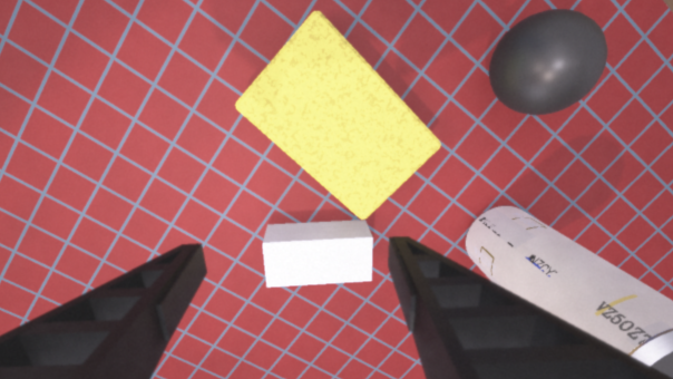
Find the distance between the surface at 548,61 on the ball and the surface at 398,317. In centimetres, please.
approx 21.1cm

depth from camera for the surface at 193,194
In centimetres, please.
It's roughly 22.5cm from the lens.

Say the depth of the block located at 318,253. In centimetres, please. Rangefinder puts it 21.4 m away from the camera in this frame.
Roughly 21.4cm. The 21.4 m figure must have the wrong number or unit.

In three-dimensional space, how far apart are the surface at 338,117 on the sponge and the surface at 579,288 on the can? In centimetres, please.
Estimated: 15cm.

